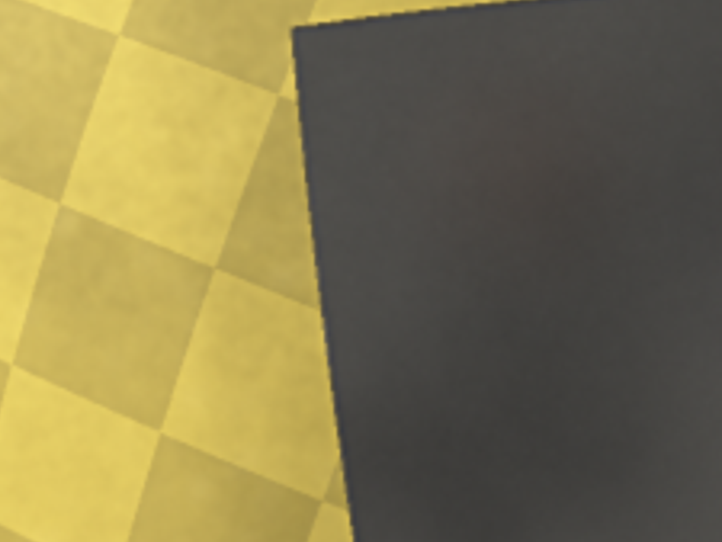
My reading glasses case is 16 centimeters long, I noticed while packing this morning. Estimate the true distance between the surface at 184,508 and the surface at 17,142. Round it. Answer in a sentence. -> The segment joining the surface at 184,508 and the surface at 17,142 has a length of 9 centimeters.
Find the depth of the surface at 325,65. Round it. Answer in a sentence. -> The camera depth at the surface at 325,65 is 16 centimeters.
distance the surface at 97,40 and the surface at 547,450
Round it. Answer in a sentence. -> Going straight from the surface at 97,40 to the surface at 547,450 covers 13 centimeters.
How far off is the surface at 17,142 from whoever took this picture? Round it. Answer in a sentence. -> The surface at 17,142 is at a depth of 22 centimeters.
